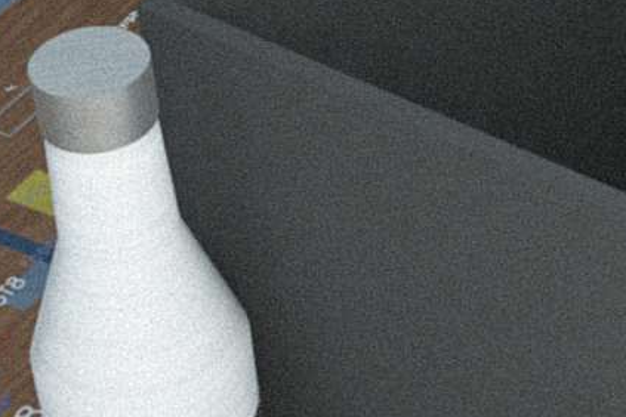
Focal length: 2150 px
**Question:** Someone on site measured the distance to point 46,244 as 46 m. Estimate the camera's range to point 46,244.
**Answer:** Roughly 2.026 m. The 46 m figure must have the wrong number or unit.

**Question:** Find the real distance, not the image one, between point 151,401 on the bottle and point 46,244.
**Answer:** around 1.483 m

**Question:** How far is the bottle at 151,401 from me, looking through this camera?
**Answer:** around 0.557 m

